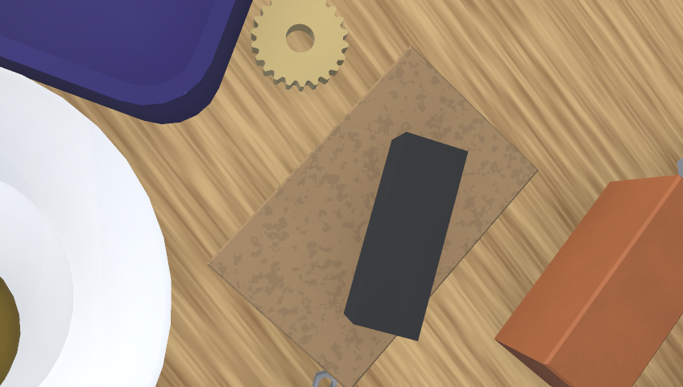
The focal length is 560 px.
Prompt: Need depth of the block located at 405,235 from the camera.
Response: Estimated at 19.9 centimeters.

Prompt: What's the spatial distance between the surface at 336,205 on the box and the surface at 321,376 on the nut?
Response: That's roughly 7.9 centimeters.

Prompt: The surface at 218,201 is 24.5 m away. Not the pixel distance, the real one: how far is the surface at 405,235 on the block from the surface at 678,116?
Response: It comes to 17.6 centimeters.

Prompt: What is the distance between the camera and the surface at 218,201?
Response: 24.5 m can't be right. It looks like about 24.5 centimeters.

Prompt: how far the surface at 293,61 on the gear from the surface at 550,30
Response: Straight line: 12.8 centimeters.

